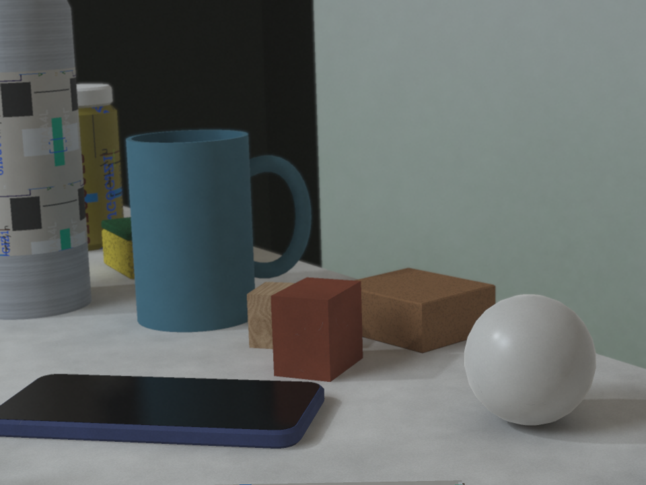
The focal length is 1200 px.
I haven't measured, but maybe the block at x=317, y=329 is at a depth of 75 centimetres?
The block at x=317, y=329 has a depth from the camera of 59.1 centimetres.
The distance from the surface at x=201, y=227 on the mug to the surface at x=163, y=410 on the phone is 17 centimetres.
